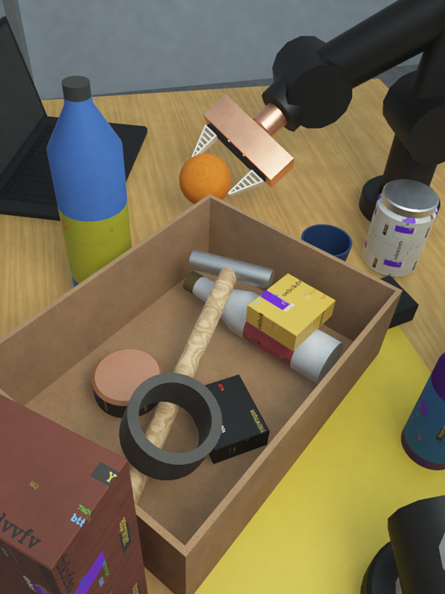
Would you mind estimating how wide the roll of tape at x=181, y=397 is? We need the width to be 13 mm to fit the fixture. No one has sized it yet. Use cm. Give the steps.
Depth ~ 56.0 cm
Opposite edges: (126, 408), (214, 446)
Span in the image = sqrt((214 - 126)**2 + (446 - 408)**2) = 96 px
Focal length ~ 560 px
Real span = depth * span in the image / focal length = 56.0 * 96 / 560 = 9.6 cm
